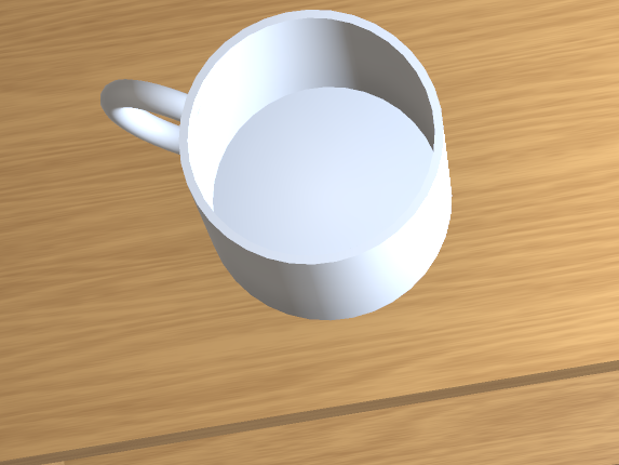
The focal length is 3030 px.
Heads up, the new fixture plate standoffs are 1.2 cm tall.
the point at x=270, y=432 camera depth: 129.4 cm.
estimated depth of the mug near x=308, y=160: 110.4 cm.
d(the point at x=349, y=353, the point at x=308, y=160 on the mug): 7.3 cm.
